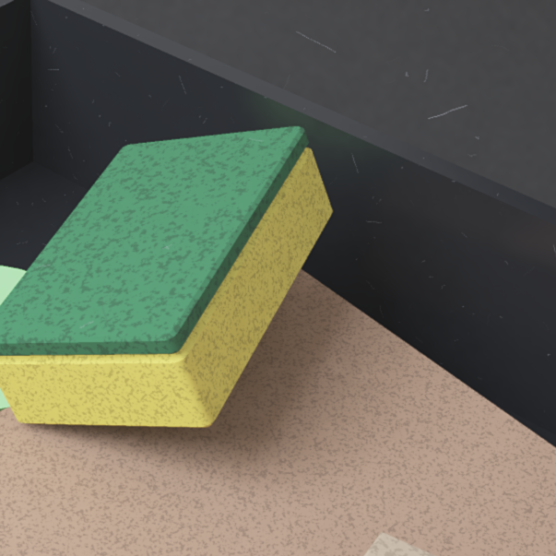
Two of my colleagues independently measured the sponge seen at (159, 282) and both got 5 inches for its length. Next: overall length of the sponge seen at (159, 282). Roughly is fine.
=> 5 inches
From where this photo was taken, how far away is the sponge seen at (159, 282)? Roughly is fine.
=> around 17 inches
